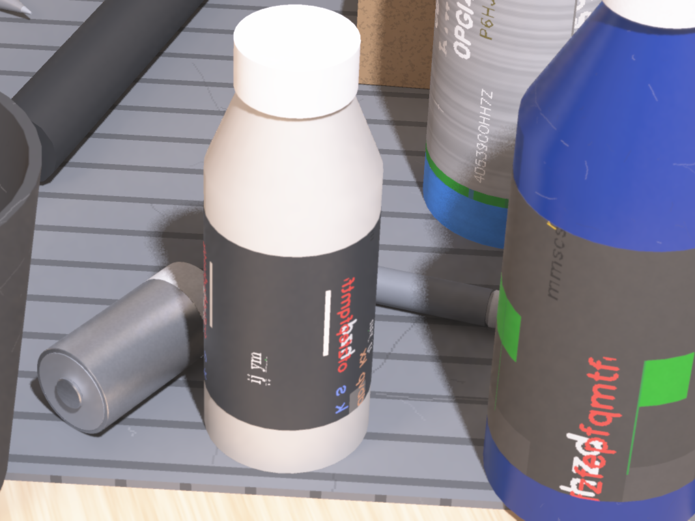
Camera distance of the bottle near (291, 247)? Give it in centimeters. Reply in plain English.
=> About 51.6 centimetres.
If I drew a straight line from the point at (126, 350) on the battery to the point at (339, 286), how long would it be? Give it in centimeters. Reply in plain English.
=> Roughly 6.8 centimetres in a straight line.
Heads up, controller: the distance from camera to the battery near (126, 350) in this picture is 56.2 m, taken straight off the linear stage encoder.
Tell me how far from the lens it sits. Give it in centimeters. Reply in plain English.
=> That 56.2 m doesn't fit this picture. I'd estimate 56.2 centimetres.
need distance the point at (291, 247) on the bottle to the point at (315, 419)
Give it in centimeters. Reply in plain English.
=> Close to 5.7 centimetres.
